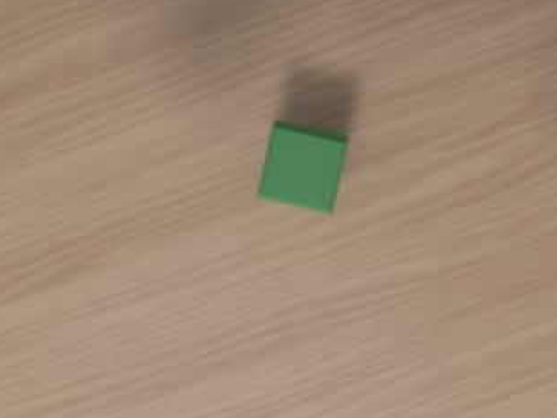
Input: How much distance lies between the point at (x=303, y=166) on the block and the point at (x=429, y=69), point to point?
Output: ~5.4 centimeters
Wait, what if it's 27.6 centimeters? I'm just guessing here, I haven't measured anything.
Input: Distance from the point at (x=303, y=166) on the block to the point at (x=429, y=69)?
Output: ~5.4 centimeters
